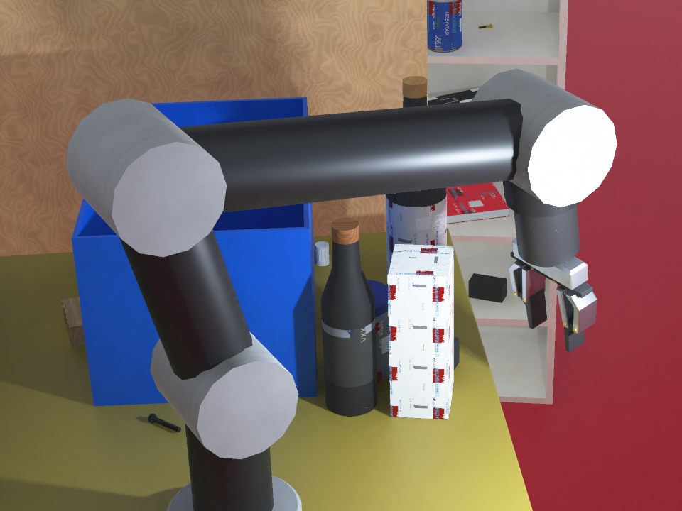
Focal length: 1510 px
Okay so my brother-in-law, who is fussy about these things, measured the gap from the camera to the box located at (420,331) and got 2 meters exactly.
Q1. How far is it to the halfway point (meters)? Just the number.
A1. 1

